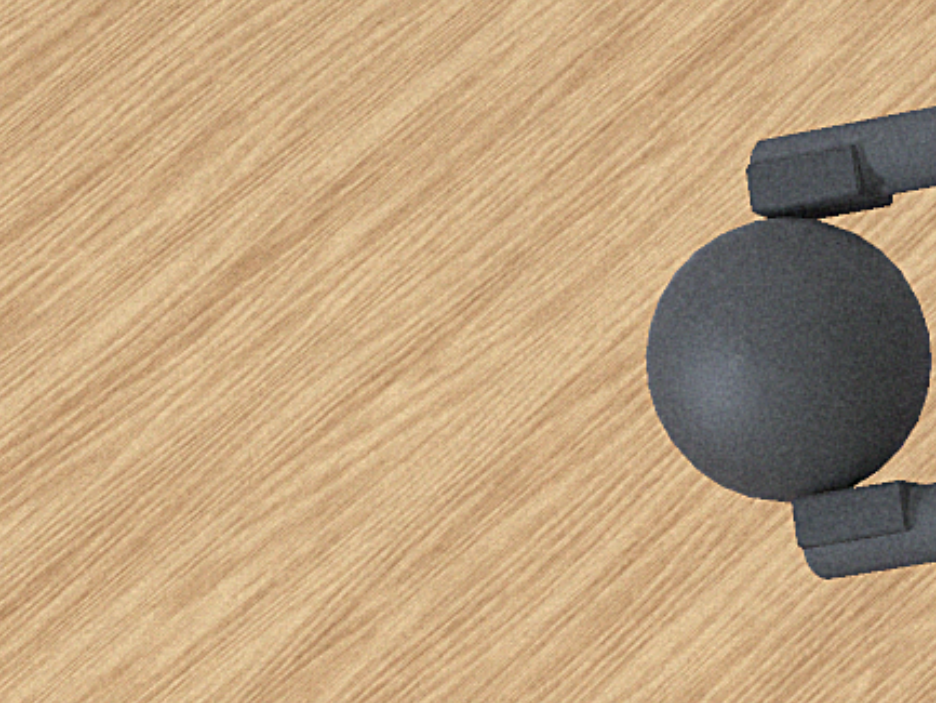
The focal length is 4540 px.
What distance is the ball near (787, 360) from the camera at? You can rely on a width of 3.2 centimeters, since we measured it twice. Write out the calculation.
Actual span ≈ 3.2 cm (given)
Edge pixels: (652, 392), (924, 324)
Span in the image = √((924 − 652)² + (392 − 324)²) = 280 px
Distance from the camera = focal length × actual span / span in the image = 4540 × 3.2 / 280 = 51.9 cm
